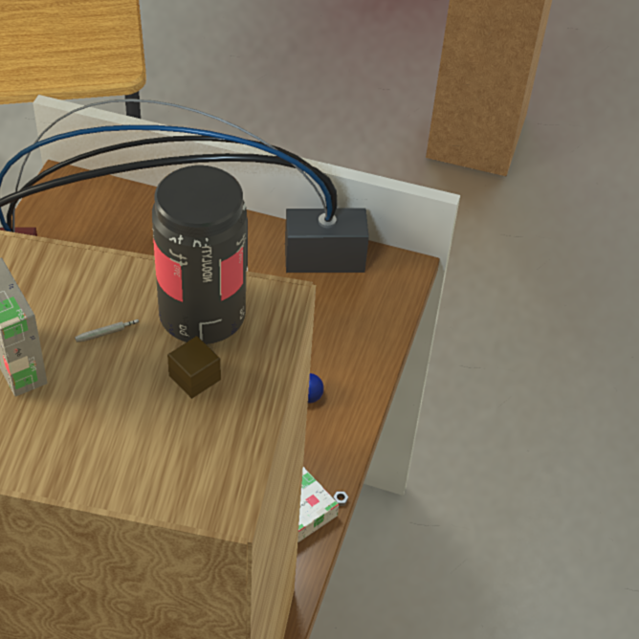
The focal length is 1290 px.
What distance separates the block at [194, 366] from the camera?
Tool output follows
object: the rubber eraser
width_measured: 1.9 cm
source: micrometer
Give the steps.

Real size ≈ 4.0 cm
Endpoints: (174, 380), (214, 353)
Size in pixels = √((214 − 174)² + (380 − 353)²) = 48 px
Depth = focal length × real size ÷ size in pixels = 1290 × 4.0 ÷ 48 = 107.5 cm
